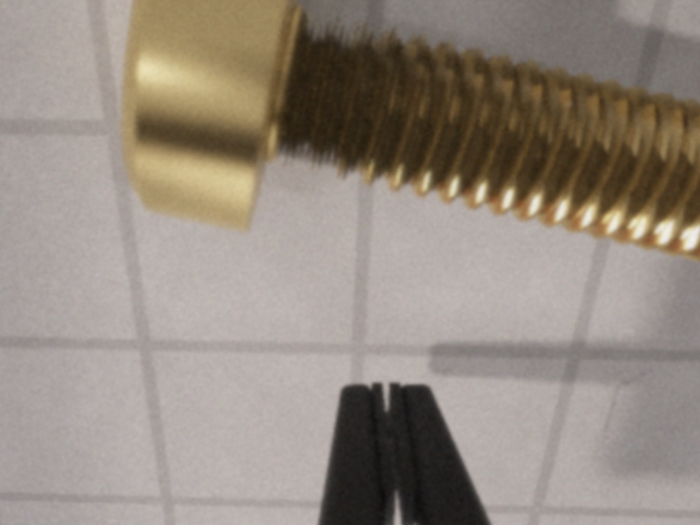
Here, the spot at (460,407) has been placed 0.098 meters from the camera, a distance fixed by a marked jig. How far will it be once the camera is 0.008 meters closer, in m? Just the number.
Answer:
0.09
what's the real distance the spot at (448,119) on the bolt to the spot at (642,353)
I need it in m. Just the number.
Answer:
0.056
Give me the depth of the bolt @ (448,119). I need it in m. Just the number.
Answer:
0.059
